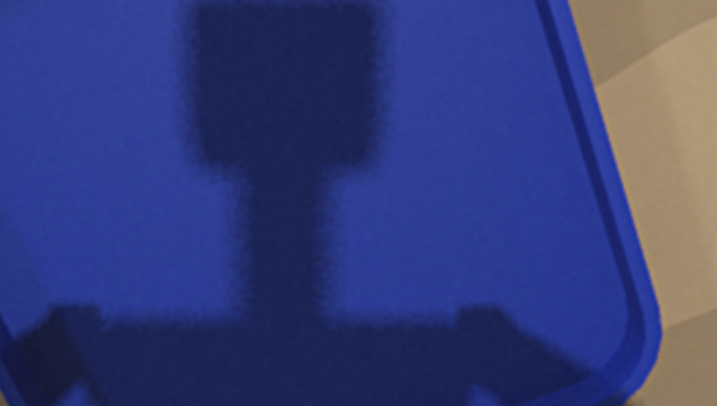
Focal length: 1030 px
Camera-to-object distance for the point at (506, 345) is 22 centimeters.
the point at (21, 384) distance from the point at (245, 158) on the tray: 6.5 centimeters.
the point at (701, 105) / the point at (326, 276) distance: 8.2 centimeters.
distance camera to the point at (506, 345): 22 centimeters.
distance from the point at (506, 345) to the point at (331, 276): 4.1 centimeters.
